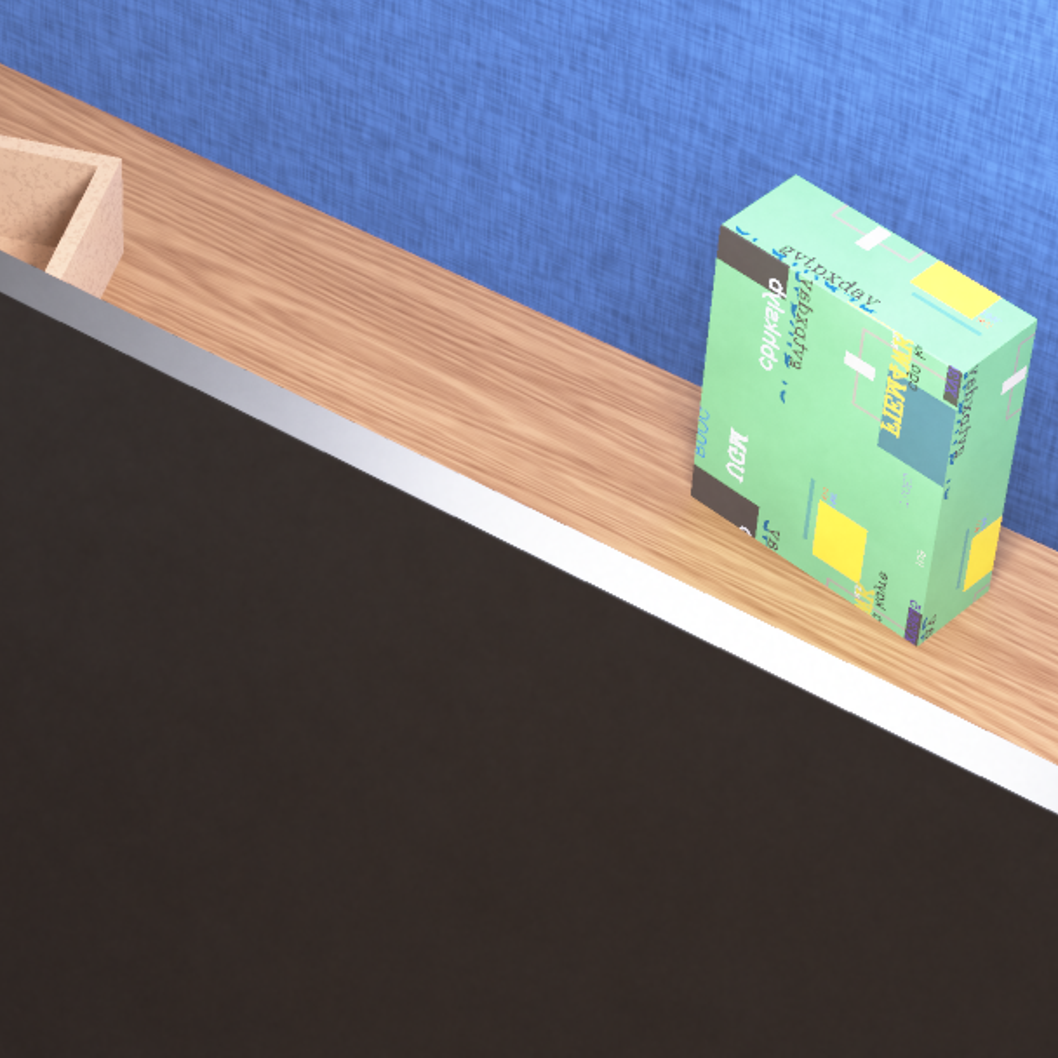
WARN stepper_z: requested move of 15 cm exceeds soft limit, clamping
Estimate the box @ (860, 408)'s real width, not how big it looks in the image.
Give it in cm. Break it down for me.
Distance from the camera ≈ 225.8 cm
Edges: (711, 323), (1005, 499)
Apparent size = sqrt((1005 - 711)^2 + (499 - 323)^2) = 343 px
Focal length ≈ 4080 px
Actual size = distance from the camera * apparent size / focal length = 225.8 * 343 / 4080 = 19.0 cm
